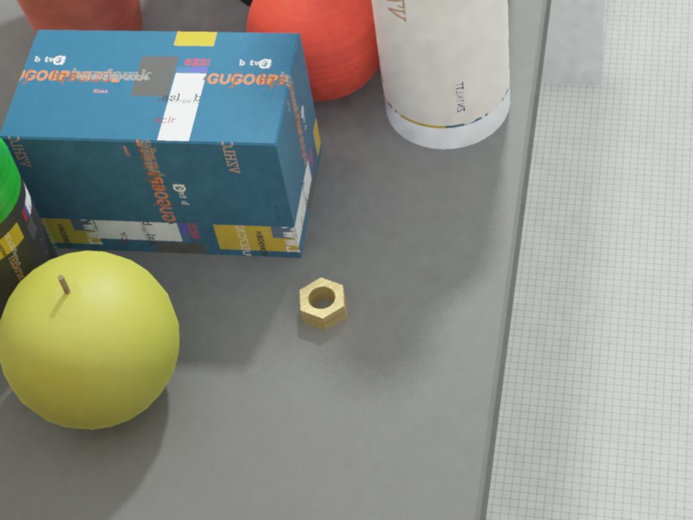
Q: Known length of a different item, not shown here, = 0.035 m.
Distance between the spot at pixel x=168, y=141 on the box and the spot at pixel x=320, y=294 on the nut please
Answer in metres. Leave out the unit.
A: 0.1
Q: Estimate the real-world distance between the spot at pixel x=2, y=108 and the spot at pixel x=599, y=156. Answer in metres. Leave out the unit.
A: 0.97
